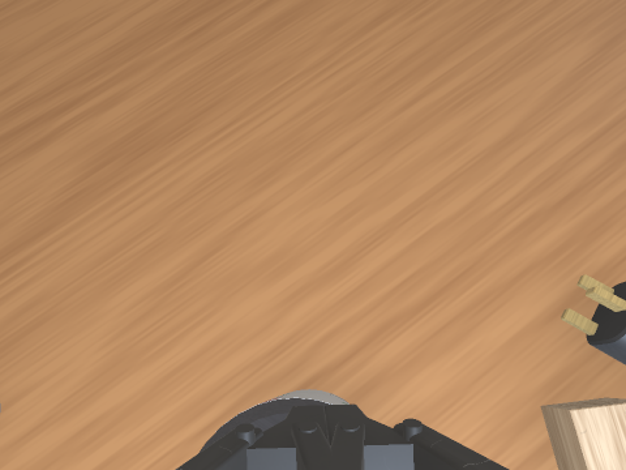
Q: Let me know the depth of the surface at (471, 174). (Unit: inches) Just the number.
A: 10.8
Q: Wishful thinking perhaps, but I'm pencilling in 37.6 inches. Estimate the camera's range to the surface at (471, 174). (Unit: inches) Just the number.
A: 10.8
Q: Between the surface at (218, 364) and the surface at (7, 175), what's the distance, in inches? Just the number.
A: 7.8
